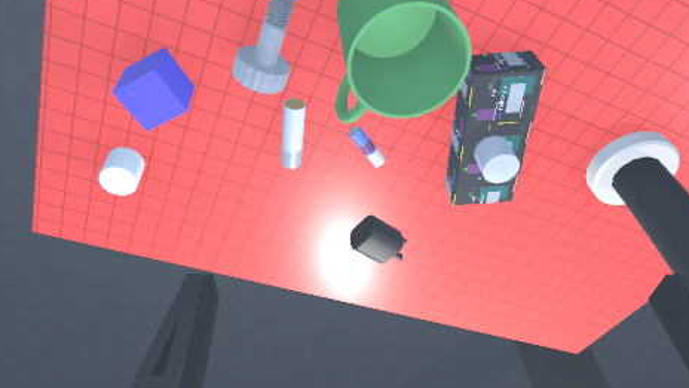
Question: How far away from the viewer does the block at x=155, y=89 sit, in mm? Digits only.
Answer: 408

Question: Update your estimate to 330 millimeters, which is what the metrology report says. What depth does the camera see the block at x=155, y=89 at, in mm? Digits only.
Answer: 330

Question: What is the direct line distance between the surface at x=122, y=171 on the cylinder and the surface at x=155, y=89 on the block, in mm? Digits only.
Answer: 88

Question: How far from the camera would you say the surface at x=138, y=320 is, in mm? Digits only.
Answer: 1752

